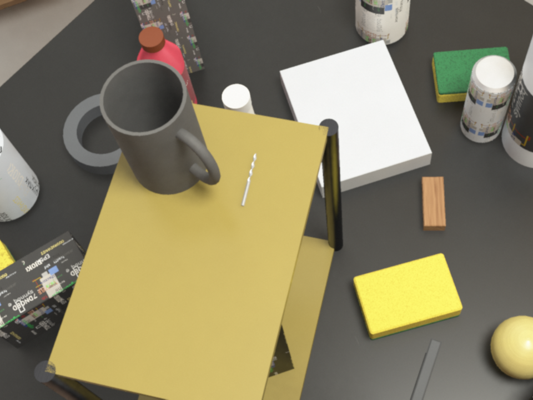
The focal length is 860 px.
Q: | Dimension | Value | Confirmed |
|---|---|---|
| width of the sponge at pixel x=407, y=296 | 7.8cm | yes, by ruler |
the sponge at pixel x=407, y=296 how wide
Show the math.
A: Physical size = 7.8 cm, as given
No estimate is needed, so the answer is 7.8 cm.
